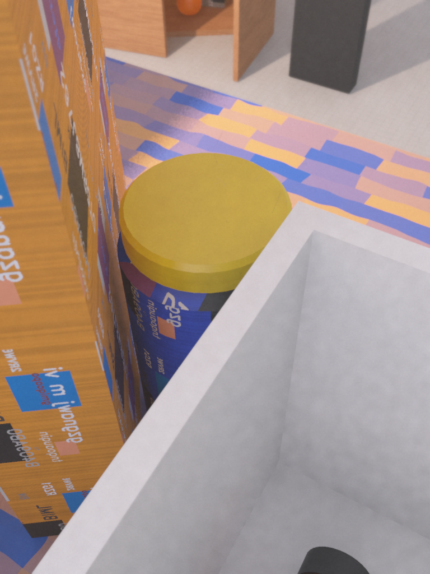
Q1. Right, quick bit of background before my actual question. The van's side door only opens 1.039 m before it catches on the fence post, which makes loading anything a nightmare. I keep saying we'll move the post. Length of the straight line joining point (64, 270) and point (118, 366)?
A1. approximately 0.093 m

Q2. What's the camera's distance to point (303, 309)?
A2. approximately 0.229 m

